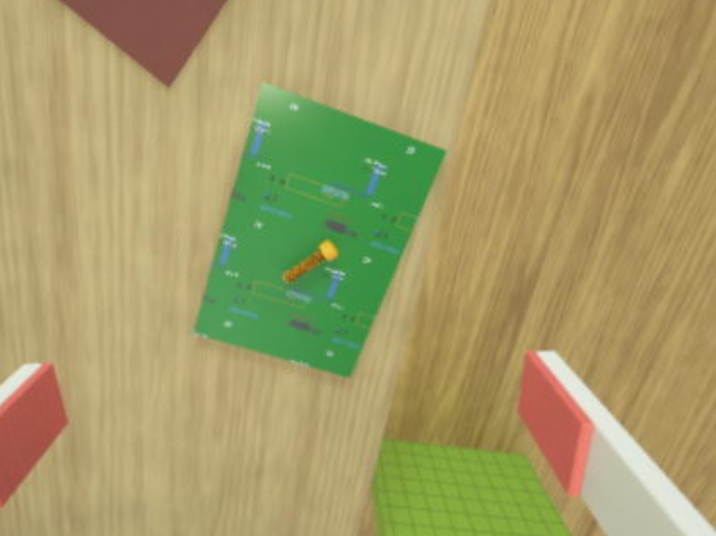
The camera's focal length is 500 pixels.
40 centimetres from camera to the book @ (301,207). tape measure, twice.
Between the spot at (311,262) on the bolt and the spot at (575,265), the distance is 124.1 centimetres.
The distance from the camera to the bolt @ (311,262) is 40.4 centimetres.
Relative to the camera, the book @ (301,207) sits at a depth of 40 centimetres.
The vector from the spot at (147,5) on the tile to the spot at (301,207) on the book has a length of 17.7 centimetres.
